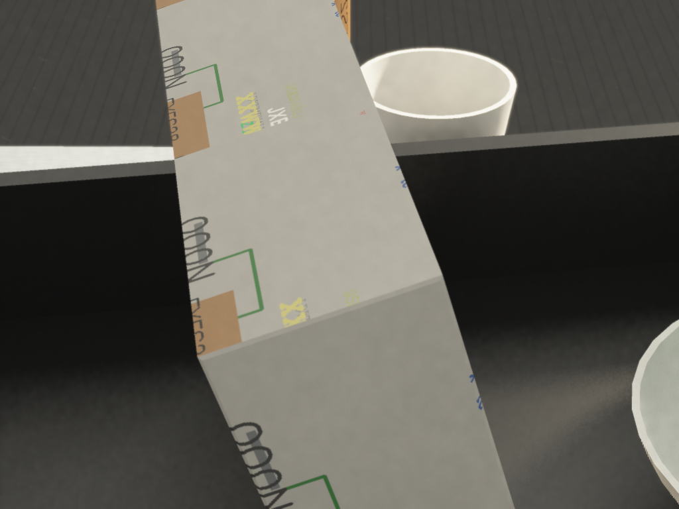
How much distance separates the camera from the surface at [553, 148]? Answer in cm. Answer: ~65.8 cm
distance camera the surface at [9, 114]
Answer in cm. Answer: ~266.2 cm
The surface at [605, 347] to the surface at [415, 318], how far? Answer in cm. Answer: ~35.2 cm
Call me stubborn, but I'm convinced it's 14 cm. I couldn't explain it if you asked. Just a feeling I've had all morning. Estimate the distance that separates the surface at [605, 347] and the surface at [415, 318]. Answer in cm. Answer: ~35.2 cm
